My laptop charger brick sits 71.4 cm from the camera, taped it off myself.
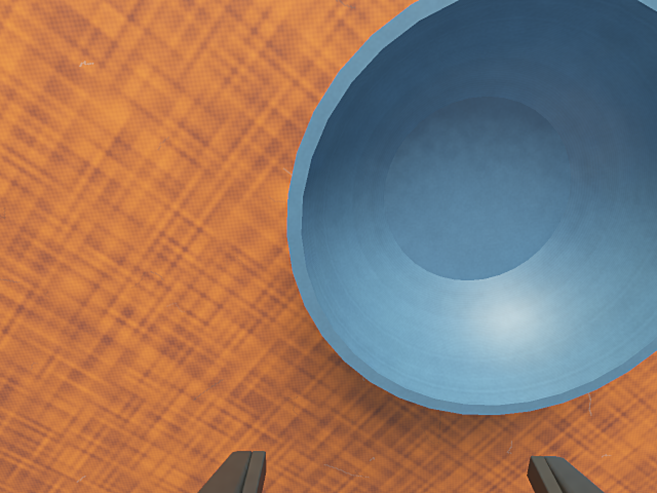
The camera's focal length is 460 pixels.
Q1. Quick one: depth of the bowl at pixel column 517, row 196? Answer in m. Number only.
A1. 0.12

